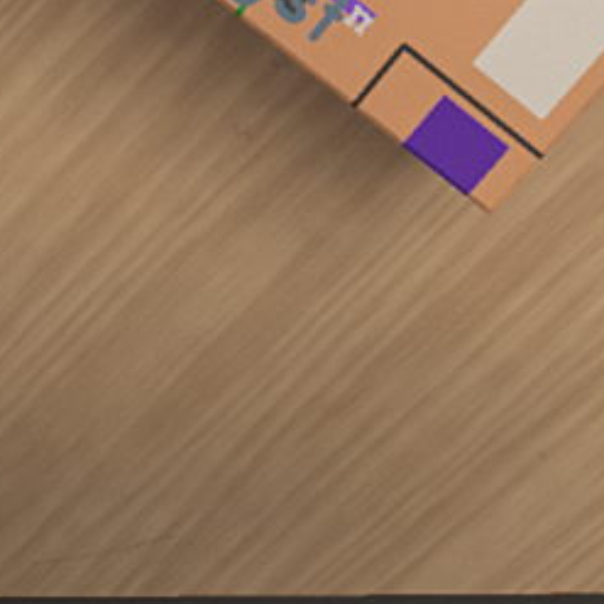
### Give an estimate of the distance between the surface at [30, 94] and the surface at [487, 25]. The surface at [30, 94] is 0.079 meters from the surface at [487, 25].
0.079 meters

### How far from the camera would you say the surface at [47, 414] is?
0.193 meters

